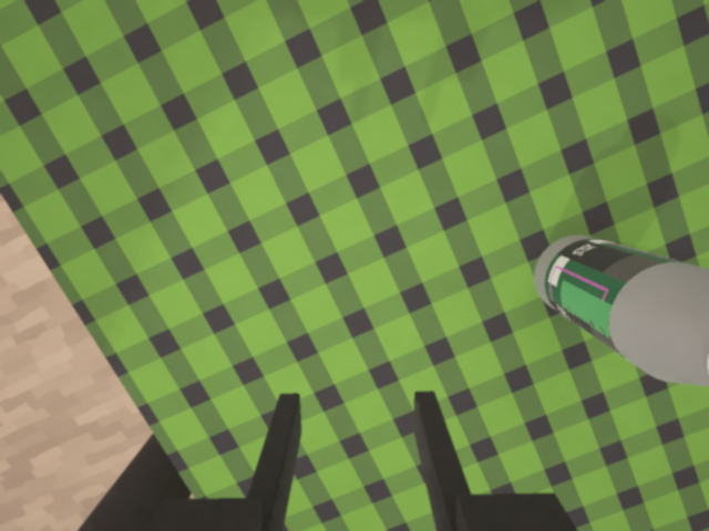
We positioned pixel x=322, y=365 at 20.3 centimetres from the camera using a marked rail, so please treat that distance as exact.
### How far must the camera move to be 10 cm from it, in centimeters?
That would be 10.3 cm.

